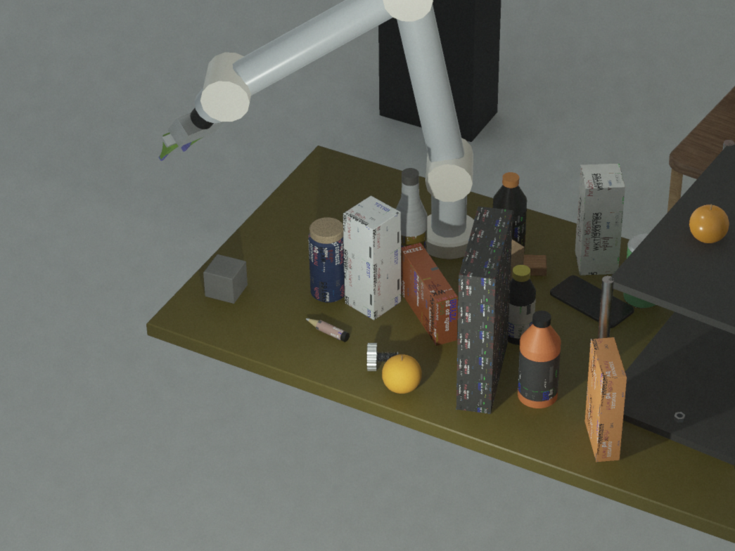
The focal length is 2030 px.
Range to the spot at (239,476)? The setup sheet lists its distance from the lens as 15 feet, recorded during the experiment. 15 feet
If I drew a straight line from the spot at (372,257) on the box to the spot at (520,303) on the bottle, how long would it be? roughly 0.9 feet
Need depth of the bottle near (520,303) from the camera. roughly 11.3 feet
